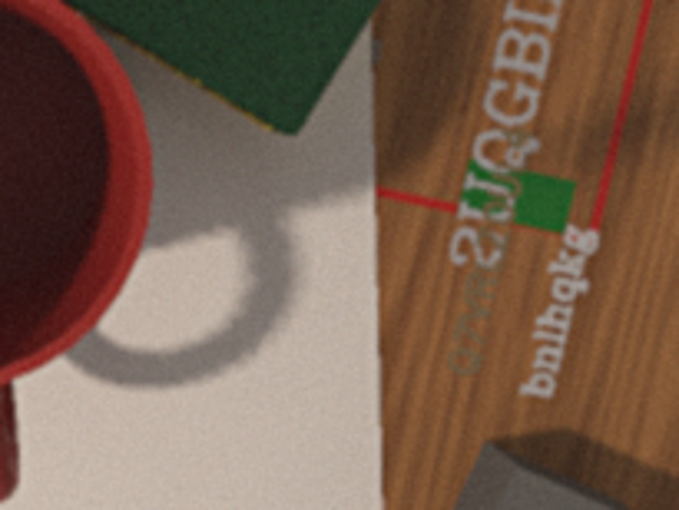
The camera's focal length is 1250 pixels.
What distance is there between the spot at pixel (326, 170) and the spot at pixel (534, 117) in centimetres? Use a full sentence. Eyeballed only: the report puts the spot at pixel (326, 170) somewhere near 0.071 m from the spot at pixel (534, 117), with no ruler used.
From the spot at pixel (326, 170) to the spot at pixel (534, 117) it is 6.1 centimetres.
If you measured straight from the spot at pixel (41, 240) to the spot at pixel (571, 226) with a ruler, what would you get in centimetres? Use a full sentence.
Between the spot at pixel (41, 240) and the spot at pixel (571, 226), the distance is 15.1 centimetres.
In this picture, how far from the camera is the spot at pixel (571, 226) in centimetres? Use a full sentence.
The distance from the camera to the spot at pixel (571, 226) is 38 centimetres.
